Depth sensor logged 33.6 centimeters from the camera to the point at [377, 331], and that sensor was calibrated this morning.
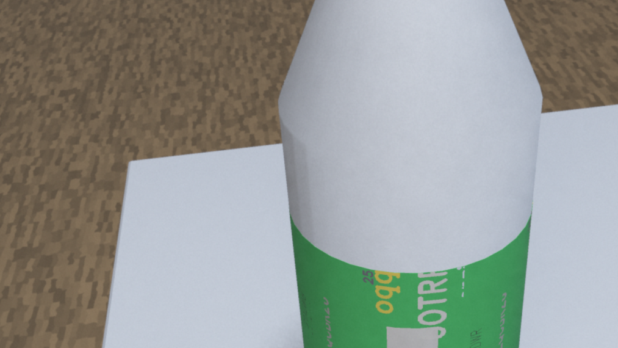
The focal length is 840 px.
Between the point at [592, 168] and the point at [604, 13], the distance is 338.7 centimeters.
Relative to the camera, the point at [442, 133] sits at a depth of 28.6 centimeters.
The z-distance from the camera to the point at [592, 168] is 70.9 centimeters.
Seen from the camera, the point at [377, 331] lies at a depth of 33.6 centimeters.
